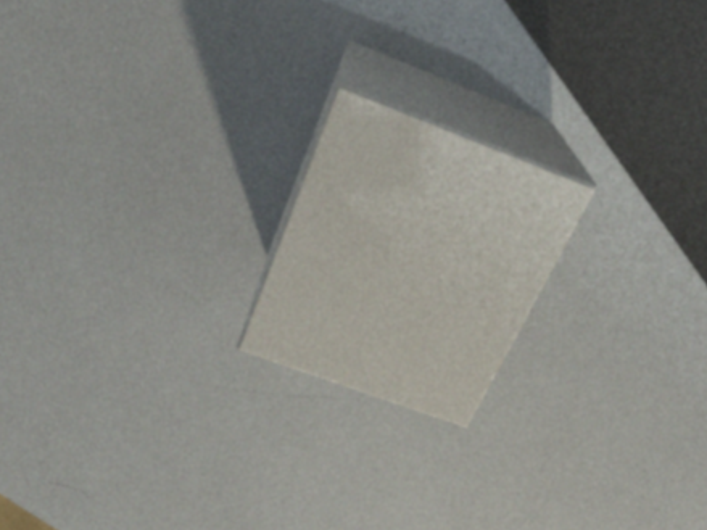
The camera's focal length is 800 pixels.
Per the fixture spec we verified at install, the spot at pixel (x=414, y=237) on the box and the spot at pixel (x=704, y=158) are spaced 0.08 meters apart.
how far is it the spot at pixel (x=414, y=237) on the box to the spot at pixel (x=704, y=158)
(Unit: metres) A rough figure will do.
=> 0.08 meters
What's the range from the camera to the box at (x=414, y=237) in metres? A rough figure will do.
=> 0.15 meters
